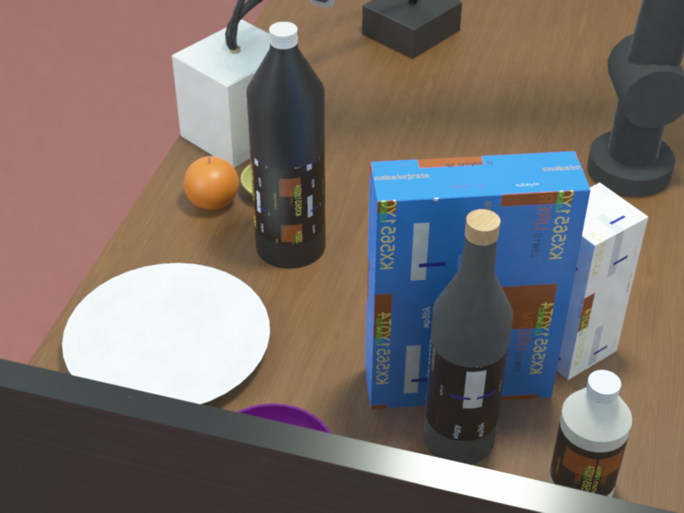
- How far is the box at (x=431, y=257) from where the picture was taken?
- Approx. 111 centimetres.
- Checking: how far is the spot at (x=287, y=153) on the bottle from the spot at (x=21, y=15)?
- Approx. 199.7 centimetres.
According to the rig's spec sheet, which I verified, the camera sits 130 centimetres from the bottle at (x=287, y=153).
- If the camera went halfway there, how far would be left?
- 65 centimetres.
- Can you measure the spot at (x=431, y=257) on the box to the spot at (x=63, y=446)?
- Approx. 49 centimetres.
